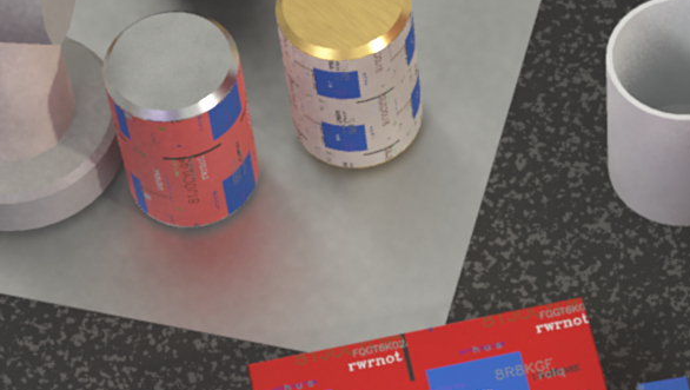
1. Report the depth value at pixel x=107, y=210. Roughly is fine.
1.7 meters
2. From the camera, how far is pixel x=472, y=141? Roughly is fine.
1.7 meters
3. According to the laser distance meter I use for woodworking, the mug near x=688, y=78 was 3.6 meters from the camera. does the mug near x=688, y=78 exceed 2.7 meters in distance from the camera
Yes
